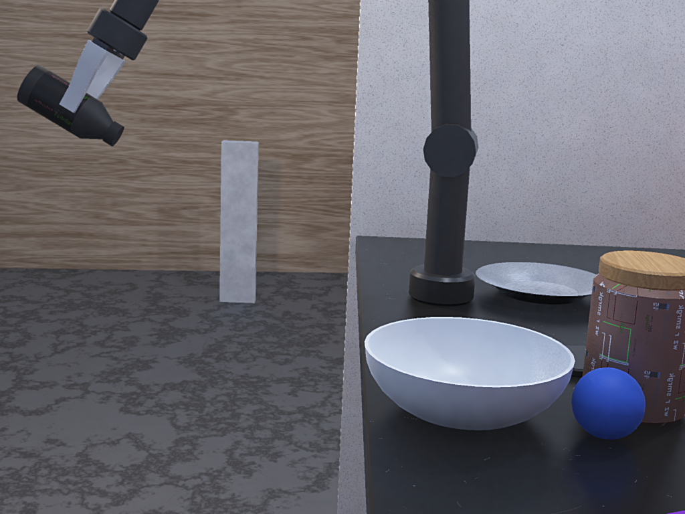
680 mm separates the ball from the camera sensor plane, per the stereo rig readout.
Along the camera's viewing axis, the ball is 680 mm out.
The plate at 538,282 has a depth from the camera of 1176 mm.
